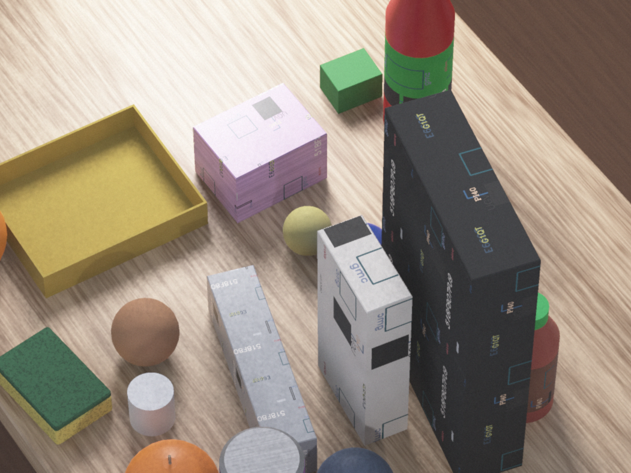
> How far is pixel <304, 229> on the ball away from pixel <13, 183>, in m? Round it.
0.3 metres
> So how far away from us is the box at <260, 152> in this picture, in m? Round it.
2.5 metres
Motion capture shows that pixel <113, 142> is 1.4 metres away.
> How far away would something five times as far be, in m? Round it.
7 metres
